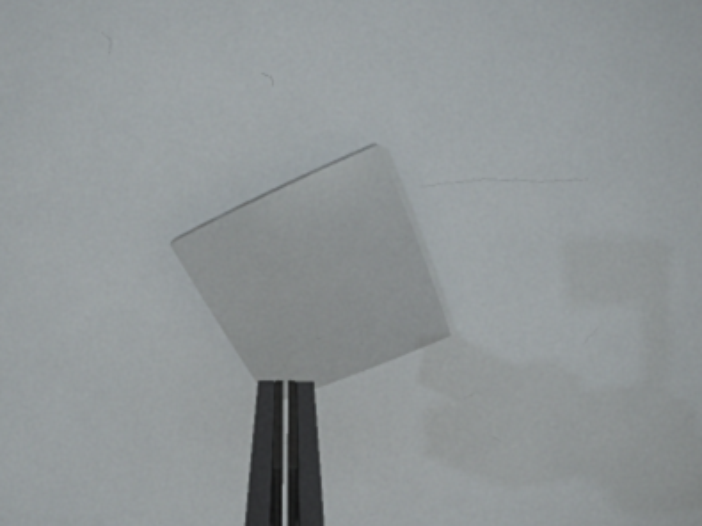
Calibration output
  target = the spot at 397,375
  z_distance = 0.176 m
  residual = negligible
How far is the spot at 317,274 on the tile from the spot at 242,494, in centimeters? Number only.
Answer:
13.1
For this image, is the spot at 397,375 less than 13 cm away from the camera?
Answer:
no
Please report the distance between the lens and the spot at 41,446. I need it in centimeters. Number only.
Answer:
17.9
